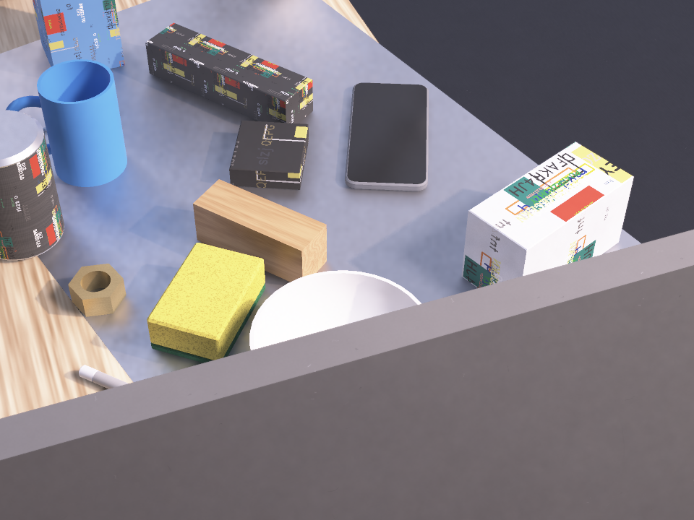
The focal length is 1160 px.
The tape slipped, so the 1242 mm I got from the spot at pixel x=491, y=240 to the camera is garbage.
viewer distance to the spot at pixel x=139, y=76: 1183 mm
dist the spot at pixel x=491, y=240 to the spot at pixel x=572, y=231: 67 mm
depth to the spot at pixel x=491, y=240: 922 mm
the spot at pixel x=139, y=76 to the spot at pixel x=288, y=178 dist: 237 mm
